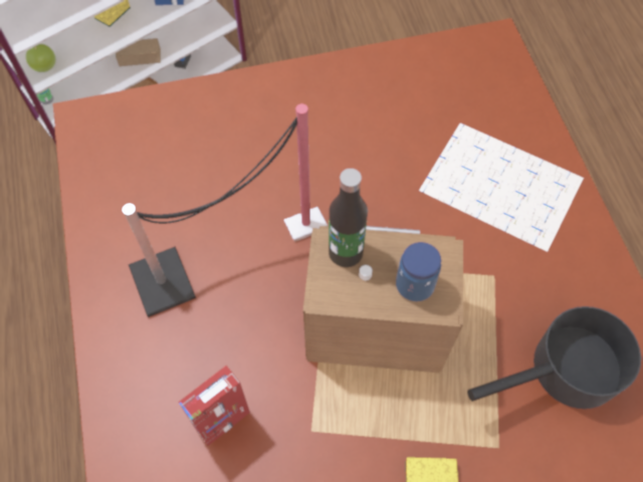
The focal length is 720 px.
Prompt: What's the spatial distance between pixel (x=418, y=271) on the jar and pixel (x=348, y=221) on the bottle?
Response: Roughly 134 mm.

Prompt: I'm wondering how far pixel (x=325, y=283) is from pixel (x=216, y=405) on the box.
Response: Around 266 mm.

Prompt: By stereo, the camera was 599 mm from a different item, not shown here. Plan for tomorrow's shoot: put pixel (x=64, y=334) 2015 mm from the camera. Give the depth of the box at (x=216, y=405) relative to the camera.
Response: 1183 mm from the camera.

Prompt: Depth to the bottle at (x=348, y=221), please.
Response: That's 1090 mm.

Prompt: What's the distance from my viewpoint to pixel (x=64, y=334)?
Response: Around 2103 mm.

